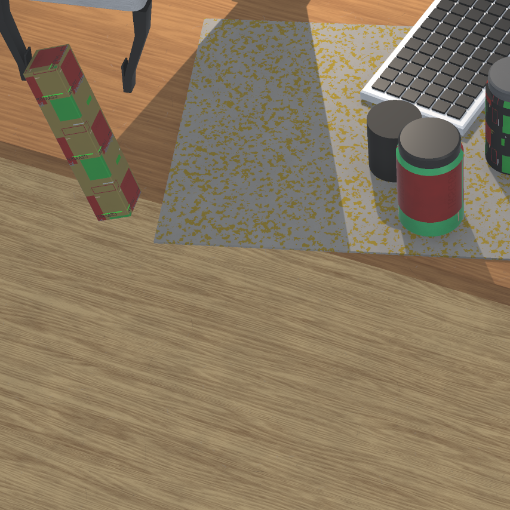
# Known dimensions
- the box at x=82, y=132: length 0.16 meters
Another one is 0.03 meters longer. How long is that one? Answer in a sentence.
It works out to 0.19 meters.
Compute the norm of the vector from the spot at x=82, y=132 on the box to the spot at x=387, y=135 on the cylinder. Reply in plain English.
Straight-line distance, the spot at x=82, y=132 on the box to the spot at x=387, y=135 on the cylinder: 0.27 meters.
